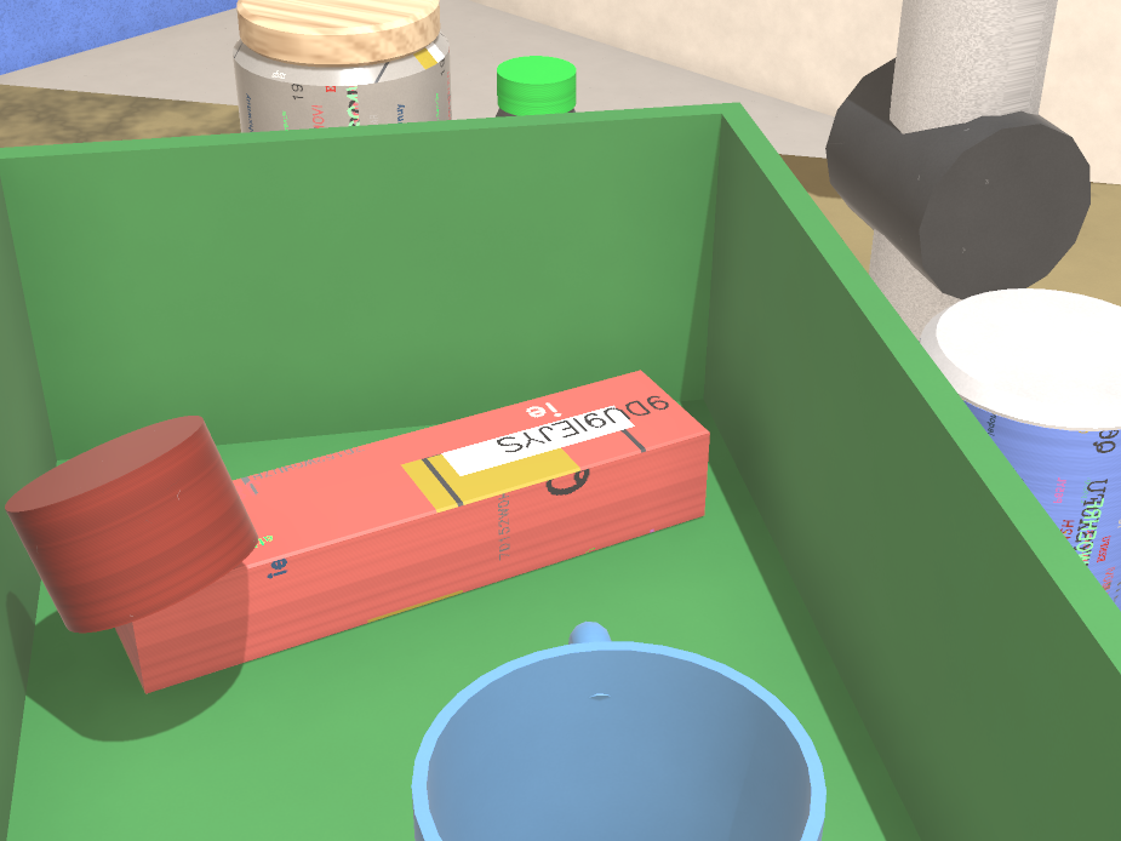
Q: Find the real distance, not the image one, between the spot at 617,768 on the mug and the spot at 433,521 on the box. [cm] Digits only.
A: 13.9
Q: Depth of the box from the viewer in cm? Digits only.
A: 50
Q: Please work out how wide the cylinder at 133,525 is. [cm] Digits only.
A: 5.5
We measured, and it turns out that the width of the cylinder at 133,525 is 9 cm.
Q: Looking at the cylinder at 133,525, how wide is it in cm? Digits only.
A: 9
